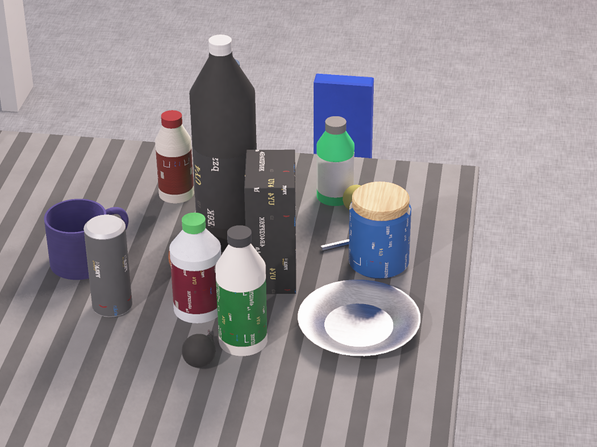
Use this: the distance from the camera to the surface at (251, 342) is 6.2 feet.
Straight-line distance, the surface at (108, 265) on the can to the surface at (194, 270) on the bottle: 0.4 feet.
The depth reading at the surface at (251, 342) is 6.2 feet.
